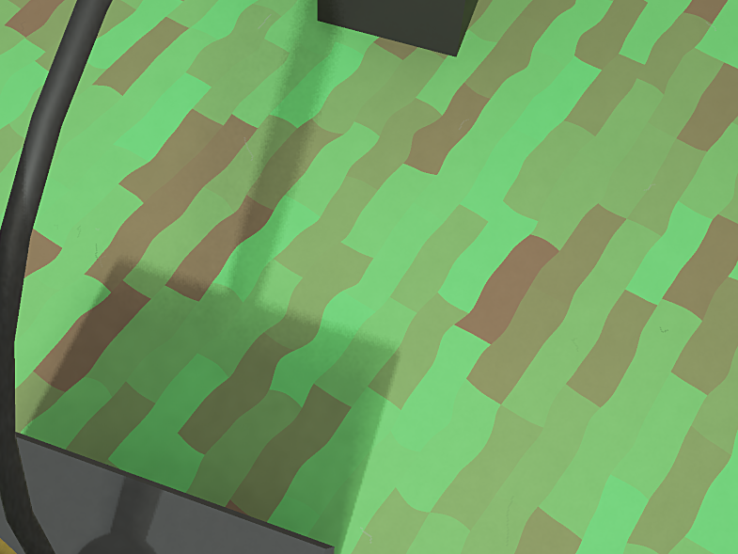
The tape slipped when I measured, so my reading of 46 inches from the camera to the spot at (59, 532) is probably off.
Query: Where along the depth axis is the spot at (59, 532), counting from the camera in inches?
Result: About 11.8 inches.
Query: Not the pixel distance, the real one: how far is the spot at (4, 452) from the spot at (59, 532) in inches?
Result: About 3 inches.
